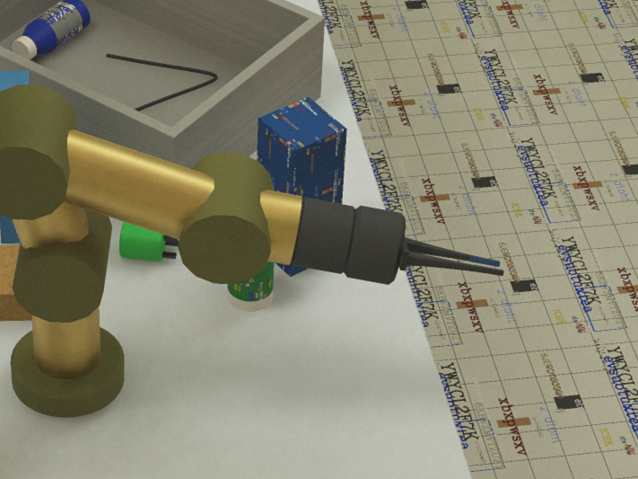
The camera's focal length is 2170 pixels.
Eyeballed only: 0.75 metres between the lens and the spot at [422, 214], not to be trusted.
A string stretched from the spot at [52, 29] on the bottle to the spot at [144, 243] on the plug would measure 0.42 metres.
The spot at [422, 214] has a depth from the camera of 3.73 metres.
